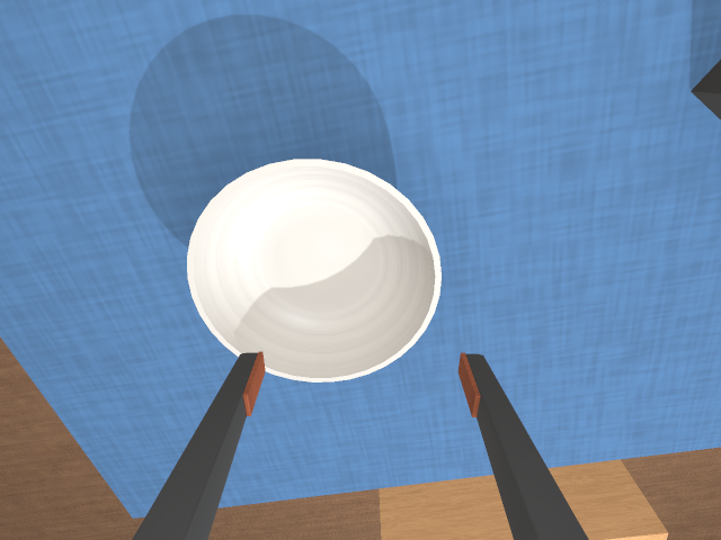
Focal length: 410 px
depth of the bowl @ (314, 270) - 21.7 centimetres.
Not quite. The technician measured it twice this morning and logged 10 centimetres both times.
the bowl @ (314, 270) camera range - 10 centimetres.
